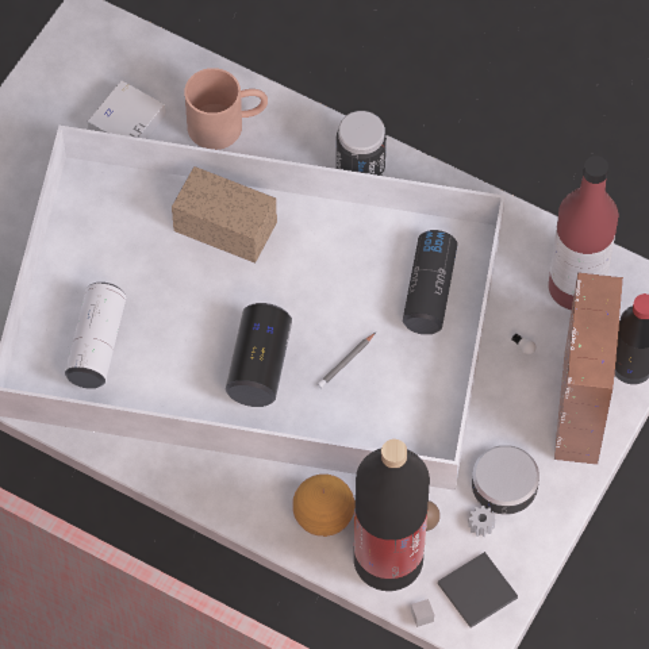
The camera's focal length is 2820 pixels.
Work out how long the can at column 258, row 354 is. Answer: 0.13 m
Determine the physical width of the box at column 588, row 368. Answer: 0.06 m
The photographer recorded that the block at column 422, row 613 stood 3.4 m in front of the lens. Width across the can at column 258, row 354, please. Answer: 0.06 m
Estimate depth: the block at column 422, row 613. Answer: 3.4 m
